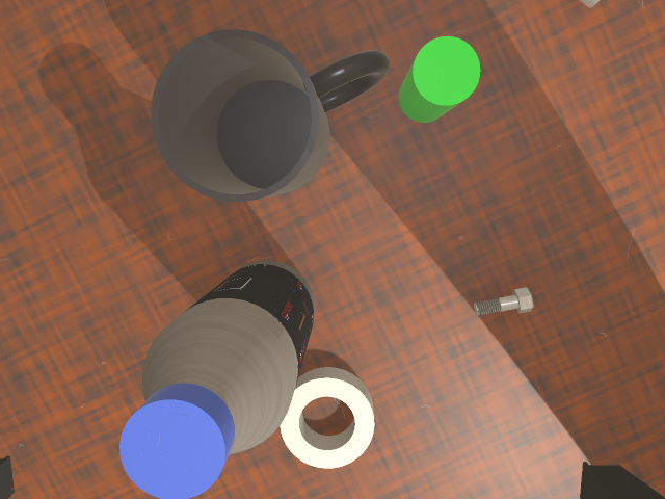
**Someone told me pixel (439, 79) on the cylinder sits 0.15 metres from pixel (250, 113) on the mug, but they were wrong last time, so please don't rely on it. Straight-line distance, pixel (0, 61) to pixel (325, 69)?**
roughly 0.208 metres

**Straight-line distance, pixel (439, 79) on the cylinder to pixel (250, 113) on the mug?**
roughly 0.119 metres

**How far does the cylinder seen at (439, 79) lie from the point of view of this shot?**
roughly 0.245 metres

